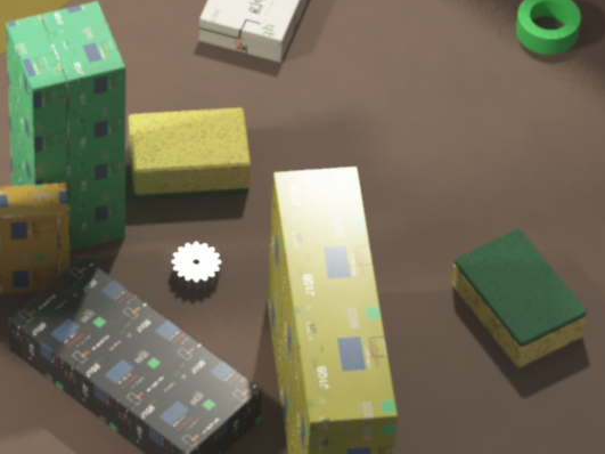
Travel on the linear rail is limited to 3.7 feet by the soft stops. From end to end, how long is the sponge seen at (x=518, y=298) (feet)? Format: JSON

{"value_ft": 0.3}

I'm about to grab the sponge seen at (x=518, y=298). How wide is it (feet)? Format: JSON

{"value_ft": 0.2}

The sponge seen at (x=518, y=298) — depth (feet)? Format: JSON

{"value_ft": 9.2}

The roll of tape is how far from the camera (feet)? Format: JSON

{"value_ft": 9.8}

